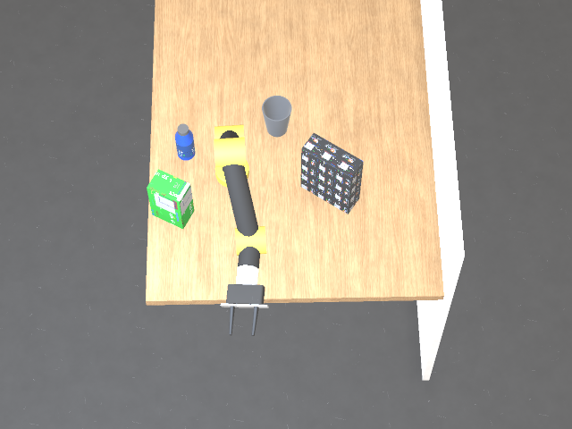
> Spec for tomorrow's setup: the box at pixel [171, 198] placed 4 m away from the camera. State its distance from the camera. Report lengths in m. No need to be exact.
3.3
